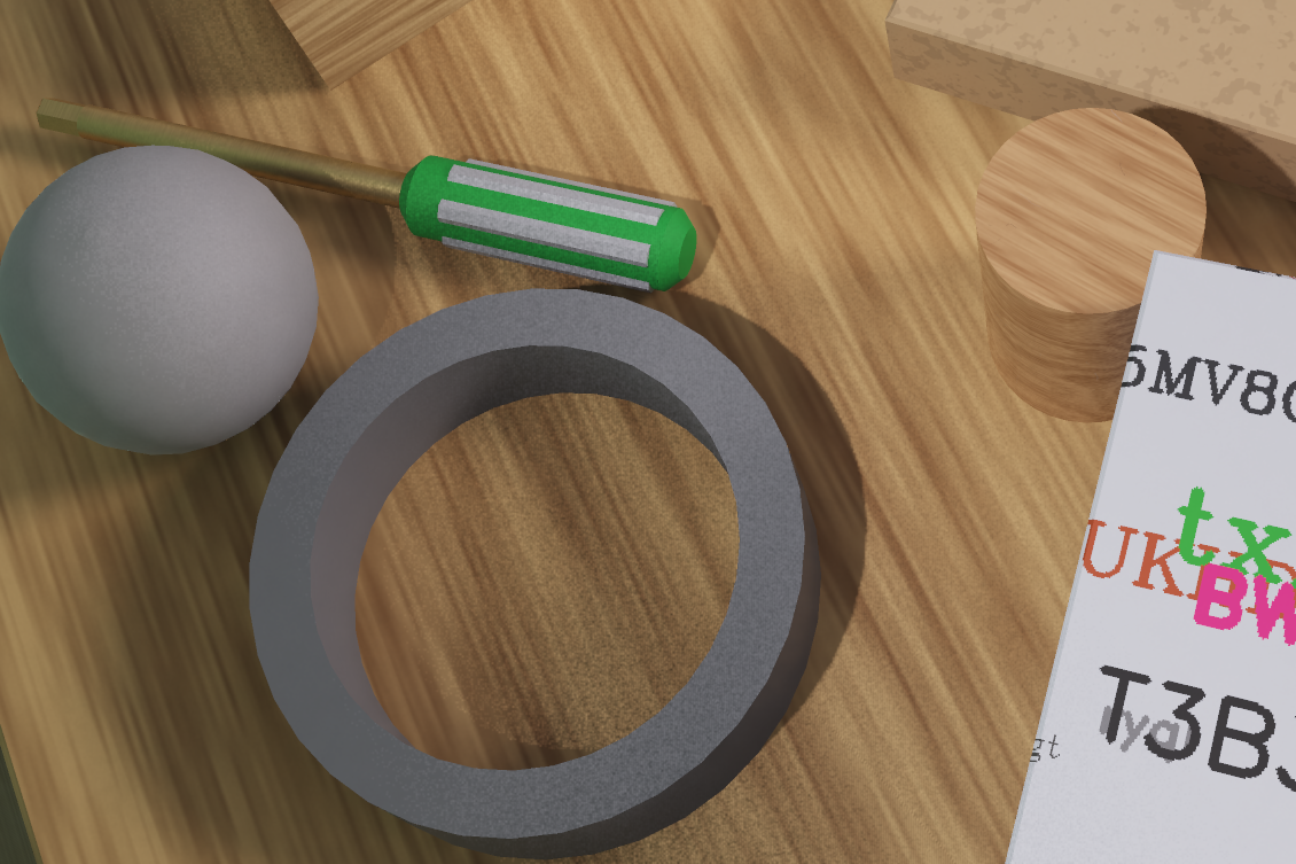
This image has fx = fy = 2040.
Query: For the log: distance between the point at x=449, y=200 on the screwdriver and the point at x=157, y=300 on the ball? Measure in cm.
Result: About 6.3 cm
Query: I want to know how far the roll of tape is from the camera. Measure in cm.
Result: About 37.4 cm
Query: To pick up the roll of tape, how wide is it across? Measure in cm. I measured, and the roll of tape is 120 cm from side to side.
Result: About 9.7 cm, going by the photo. Is 120 cm a typo?
